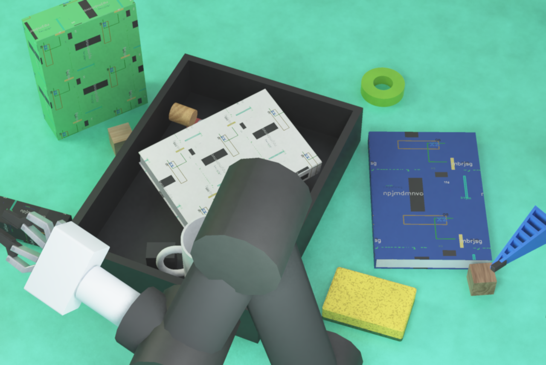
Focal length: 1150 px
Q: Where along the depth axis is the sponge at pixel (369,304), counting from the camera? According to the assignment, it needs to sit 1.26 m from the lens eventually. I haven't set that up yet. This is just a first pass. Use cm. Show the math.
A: True span: about 11.6 cm
Opposite edges: (328, 292), (409, 315)
Span in the image = sqrt((409 - 328)^2 + (315 - 292)^2) = 84 px
Distance from the camera = focal length * true span / span in the image = 1150 * 11.6 / 84 = 158.8 cm
